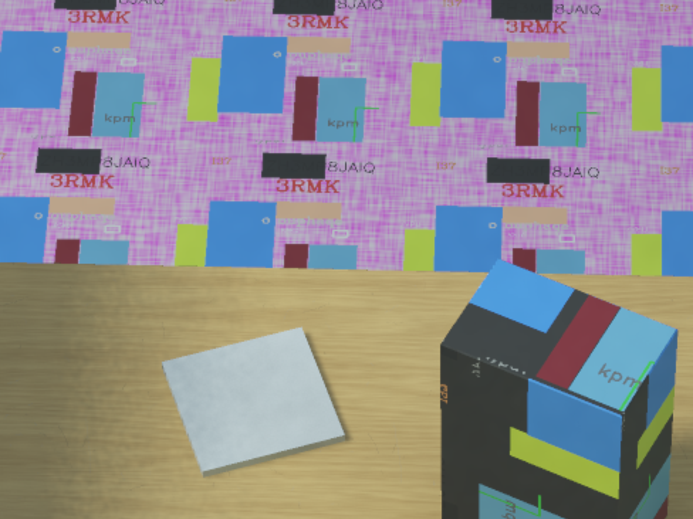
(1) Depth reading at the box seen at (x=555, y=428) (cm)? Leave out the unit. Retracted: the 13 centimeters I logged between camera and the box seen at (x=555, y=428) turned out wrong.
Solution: 224
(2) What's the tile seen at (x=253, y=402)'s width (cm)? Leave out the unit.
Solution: 8
